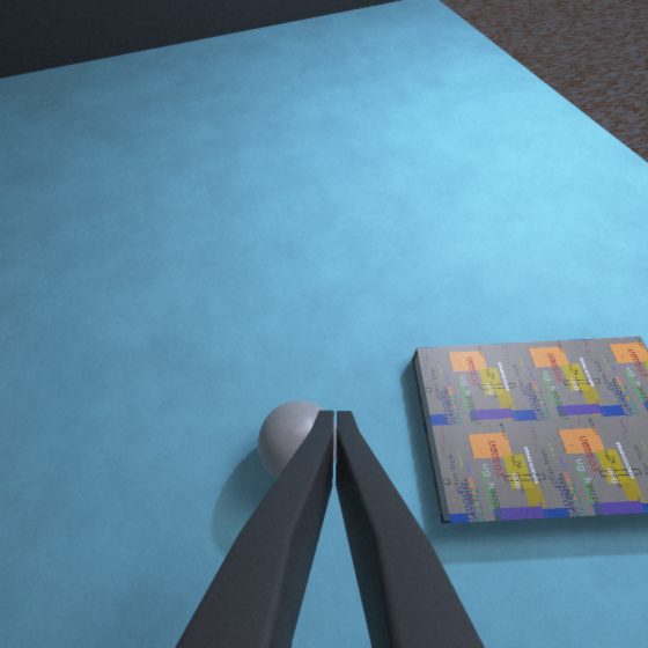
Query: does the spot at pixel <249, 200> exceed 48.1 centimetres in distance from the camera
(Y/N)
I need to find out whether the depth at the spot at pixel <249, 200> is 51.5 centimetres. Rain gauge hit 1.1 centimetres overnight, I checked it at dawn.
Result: N
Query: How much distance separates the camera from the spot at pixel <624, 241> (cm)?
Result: 37.4 centimetres
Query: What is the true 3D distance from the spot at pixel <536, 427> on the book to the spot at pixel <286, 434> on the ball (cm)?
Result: 18 centimetres
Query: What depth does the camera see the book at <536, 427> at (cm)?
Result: 26.1 centimetres
